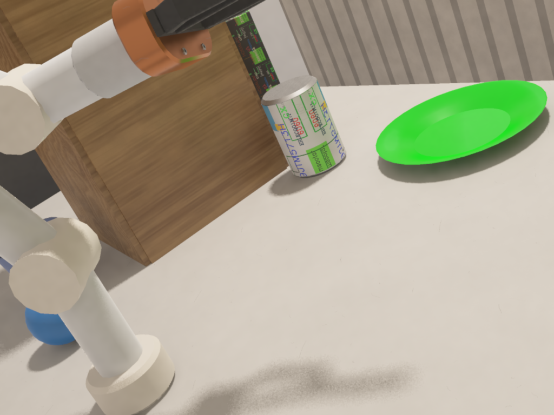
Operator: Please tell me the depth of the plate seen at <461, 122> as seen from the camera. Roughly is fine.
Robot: About 78 centimetres.
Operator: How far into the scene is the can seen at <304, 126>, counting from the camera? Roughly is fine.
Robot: About 79 centimetres.
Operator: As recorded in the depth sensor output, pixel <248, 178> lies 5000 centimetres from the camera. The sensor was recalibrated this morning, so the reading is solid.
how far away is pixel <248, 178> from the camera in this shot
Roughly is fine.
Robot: It looks closer to 85 centimetres, so I'd double-check that 5000 centimetres.
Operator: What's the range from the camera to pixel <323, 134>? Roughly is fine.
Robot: About 80 centimetres.
